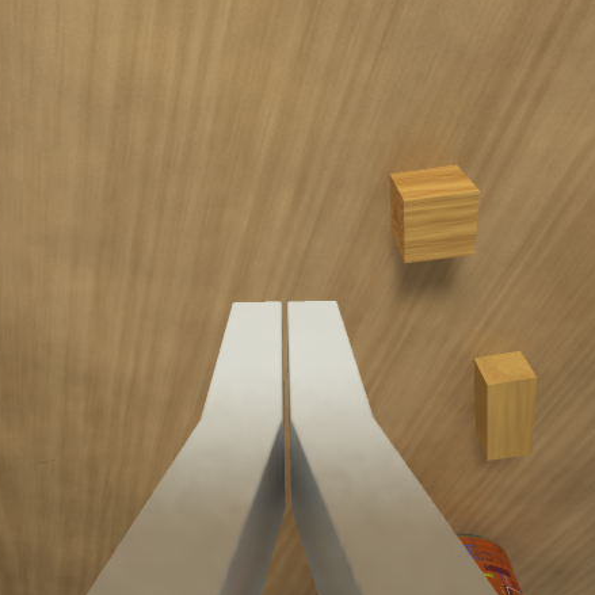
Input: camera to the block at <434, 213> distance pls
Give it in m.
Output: Roughly 0.178 m from the viewpoint.
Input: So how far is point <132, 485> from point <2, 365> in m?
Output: The distance is about 0.113 m.
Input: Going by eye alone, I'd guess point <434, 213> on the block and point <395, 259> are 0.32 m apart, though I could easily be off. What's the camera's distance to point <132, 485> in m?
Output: Point <132, 485> sits about 0.307 m away.
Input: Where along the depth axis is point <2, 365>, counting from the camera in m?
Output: Roughly 0.247 m.
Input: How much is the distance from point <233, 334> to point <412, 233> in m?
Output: Approximately 0.121 m.
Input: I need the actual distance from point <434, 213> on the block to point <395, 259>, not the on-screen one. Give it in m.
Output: Straight line: 0.044 m.
